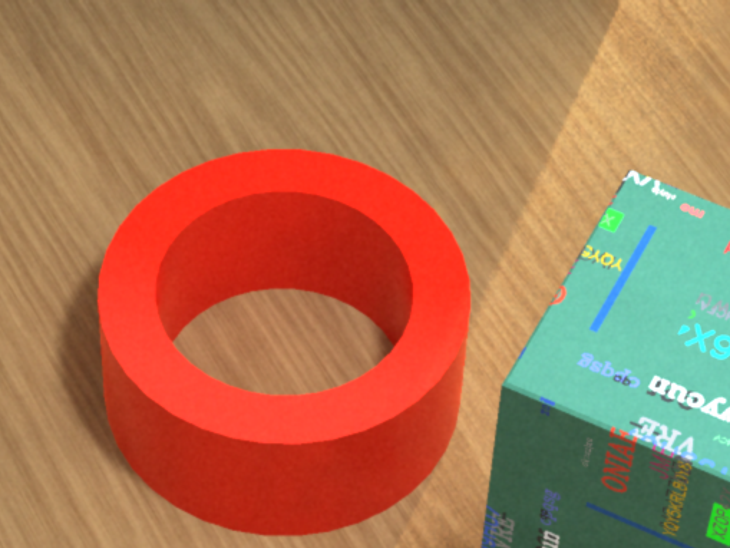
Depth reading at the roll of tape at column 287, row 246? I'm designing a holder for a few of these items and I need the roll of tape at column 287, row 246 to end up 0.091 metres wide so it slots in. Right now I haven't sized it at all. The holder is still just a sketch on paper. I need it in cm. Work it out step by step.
Actual size ≈ 10.6 cm
Edge pixels: (101, 342), (466, 342)
Size in the image = 466 − 101 = 365 px
Focal length ≈ 2830 px
Distance from the camera = focal length × actual size ÷ size in the image = 2830 × 10.6 ÷ 365 = 82.2 cm
